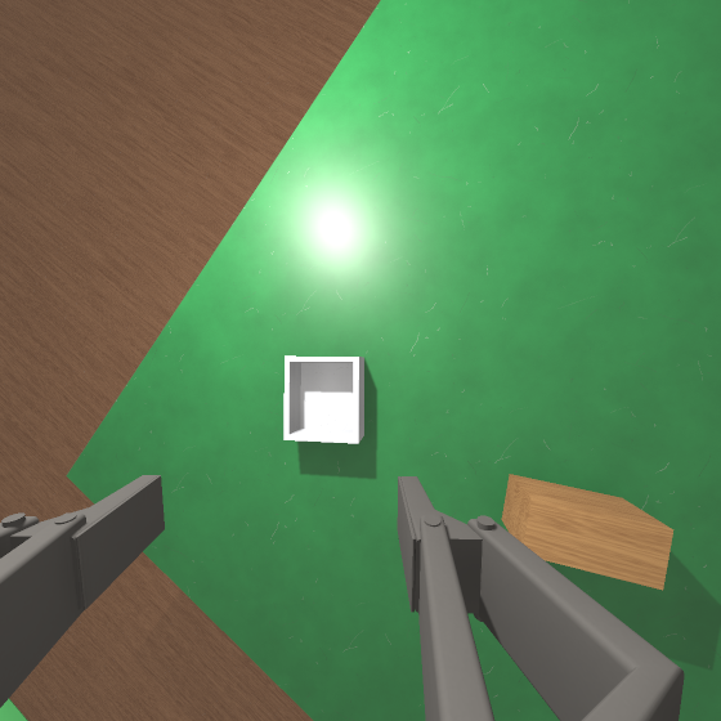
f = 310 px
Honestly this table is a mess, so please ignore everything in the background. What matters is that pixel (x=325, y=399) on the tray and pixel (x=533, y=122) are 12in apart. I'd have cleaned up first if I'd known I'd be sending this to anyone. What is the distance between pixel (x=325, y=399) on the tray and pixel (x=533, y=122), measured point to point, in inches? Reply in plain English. Between pixel (x=325, y=399) on the tray and pixel (x=533, y=122), the distance is 12in.
